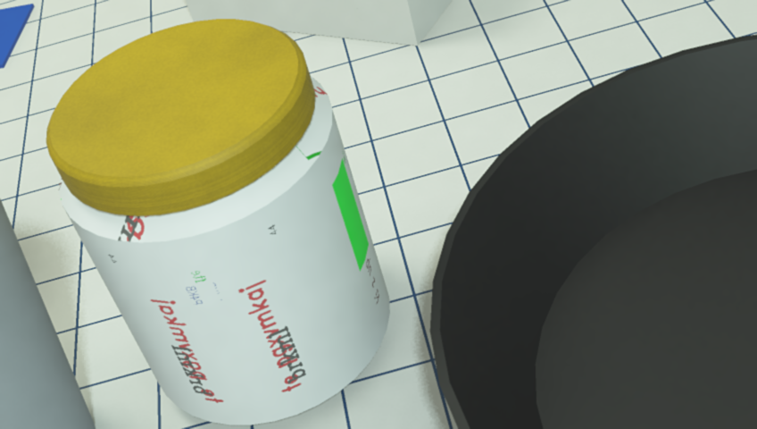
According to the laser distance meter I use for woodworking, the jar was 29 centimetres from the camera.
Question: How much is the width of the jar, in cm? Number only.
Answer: 7.7

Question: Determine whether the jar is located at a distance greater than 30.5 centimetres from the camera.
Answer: No

